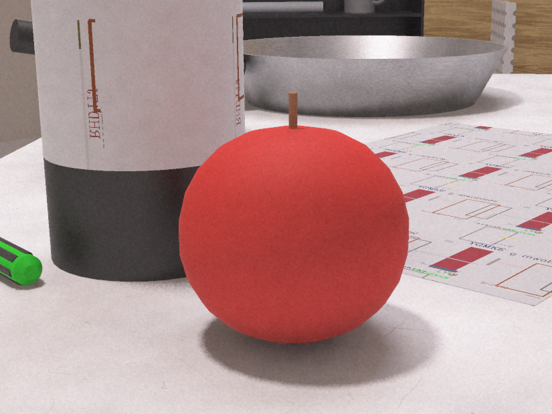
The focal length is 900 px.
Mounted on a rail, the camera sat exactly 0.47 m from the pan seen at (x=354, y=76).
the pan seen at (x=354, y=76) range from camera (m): 0.47
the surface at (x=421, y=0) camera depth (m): 1.475
